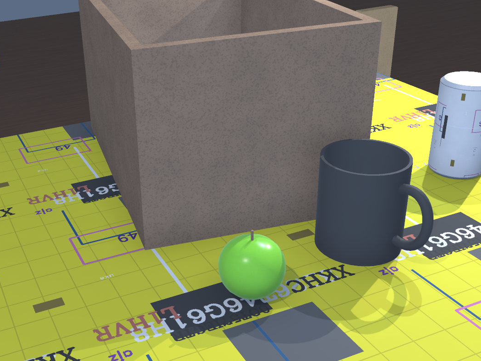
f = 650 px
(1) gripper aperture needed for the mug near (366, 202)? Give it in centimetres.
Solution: about 11 centimeters
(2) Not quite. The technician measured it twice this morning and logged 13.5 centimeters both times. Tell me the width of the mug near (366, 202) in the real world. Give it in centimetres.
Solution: 13.5 centimeters
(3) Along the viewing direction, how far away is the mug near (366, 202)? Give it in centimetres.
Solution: about 76.5 centimeters
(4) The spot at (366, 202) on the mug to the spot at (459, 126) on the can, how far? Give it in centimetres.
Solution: about 29.7 centimeters
